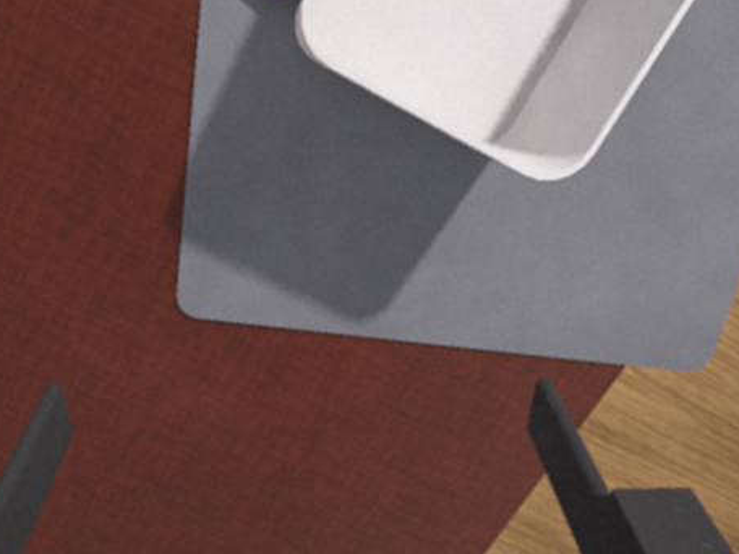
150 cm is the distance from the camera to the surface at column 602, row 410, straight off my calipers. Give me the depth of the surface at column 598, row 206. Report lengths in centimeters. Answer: It's 33.7 centimeters away.
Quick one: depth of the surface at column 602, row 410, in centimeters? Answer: 150 centimeters, as you mentioned.
